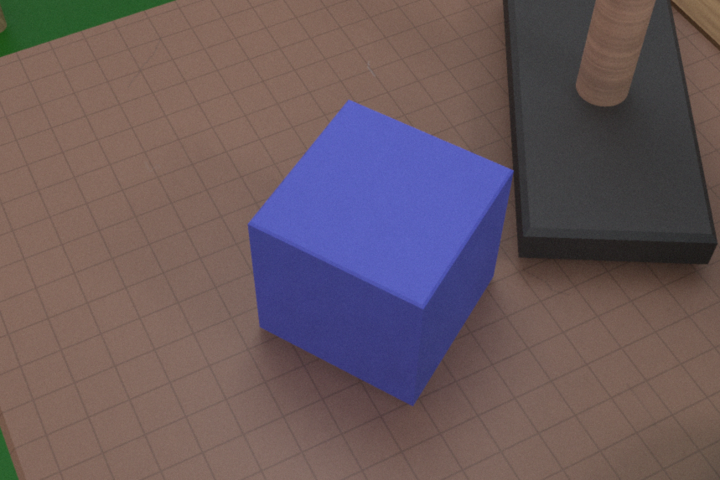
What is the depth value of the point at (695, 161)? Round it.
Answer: 35 cm
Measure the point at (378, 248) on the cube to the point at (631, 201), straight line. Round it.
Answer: 10 cm
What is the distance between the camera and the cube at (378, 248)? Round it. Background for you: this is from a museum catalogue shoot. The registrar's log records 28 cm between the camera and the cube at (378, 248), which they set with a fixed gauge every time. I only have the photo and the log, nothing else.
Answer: 28 cm
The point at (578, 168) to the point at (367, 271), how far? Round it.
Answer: 10 cm
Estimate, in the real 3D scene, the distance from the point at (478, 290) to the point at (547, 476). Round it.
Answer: 6 cm
